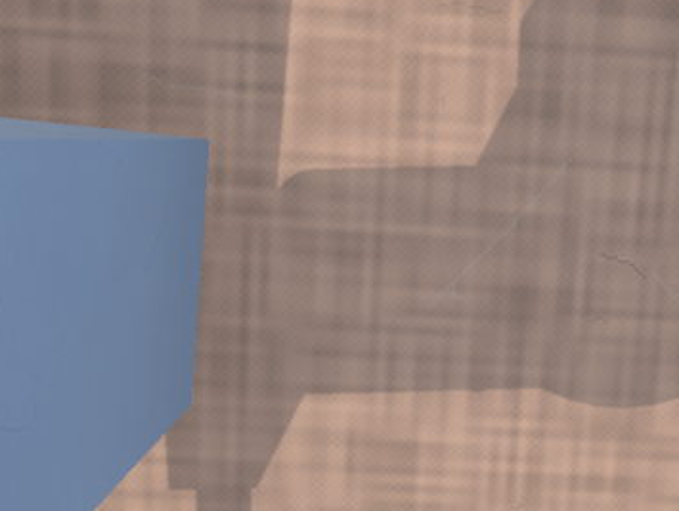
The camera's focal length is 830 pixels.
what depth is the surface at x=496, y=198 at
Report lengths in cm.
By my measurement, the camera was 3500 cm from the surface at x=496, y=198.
About 12.8 cm, going by the photo. Is 3500 cm a typo?
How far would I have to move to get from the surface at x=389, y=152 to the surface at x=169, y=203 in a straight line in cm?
3.4 cm
